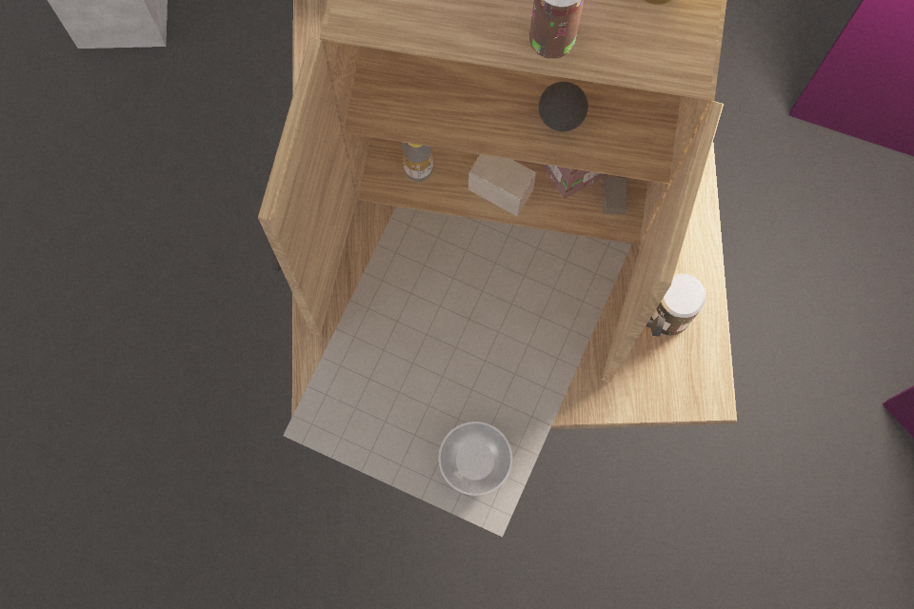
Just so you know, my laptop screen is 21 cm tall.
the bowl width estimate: 11 cm
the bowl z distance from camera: 192 cm
